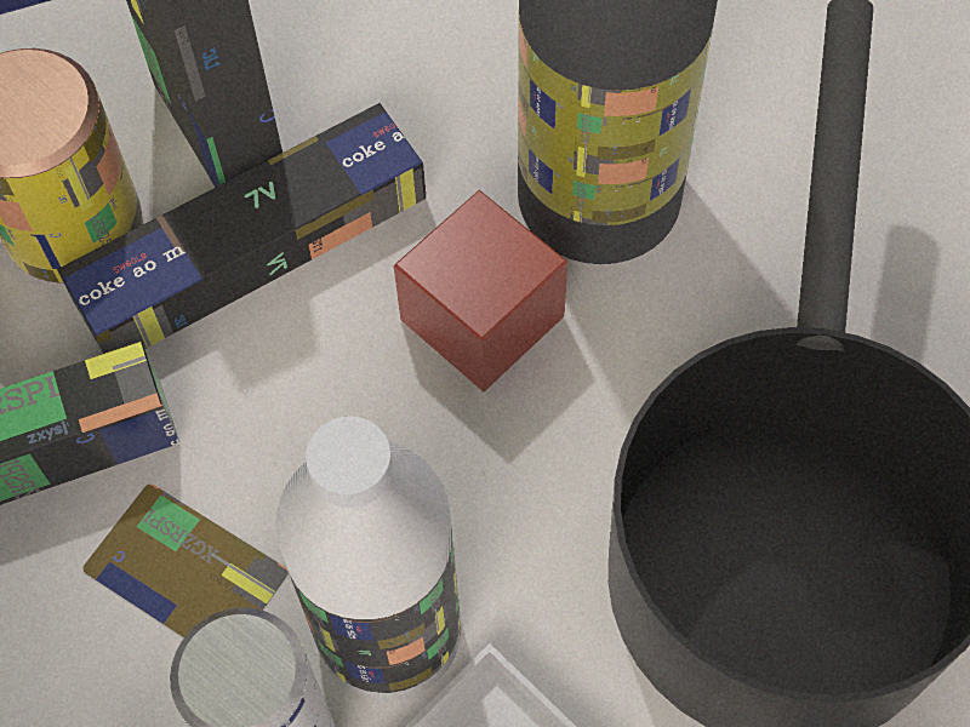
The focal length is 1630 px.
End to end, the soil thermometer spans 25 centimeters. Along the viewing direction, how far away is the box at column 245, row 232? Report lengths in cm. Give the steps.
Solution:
Real size ≈ 18.8 cm
Edges: (83, 318), (412, 148)
Apparent size = √((412 − 83)² + (318 − 148)²) = 370 px
Depth = focal length × real size / apparent size = 1630 × 18.8 / 370 = 82.8 cm
